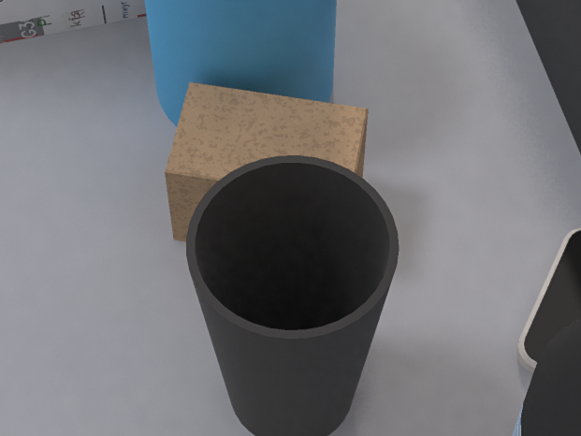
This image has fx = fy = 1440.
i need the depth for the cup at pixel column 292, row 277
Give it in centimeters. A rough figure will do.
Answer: 54
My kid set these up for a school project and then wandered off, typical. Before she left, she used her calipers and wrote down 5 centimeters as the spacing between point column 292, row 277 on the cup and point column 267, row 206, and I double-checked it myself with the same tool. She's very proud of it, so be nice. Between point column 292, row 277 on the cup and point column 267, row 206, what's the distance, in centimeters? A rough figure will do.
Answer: 5
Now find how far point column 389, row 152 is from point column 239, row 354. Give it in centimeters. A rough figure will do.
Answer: 19
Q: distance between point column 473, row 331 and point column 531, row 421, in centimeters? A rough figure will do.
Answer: 18
